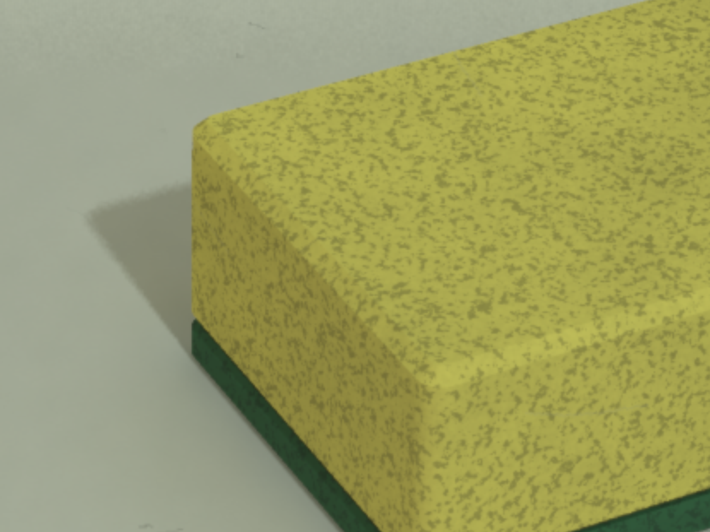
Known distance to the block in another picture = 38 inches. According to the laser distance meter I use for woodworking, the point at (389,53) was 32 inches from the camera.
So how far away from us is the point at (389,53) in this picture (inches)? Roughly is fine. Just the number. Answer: 32
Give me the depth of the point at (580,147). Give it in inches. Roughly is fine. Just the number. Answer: 28
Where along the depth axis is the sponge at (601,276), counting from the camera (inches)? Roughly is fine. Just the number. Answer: 26
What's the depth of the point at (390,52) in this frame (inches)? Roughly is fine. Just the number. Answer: 32
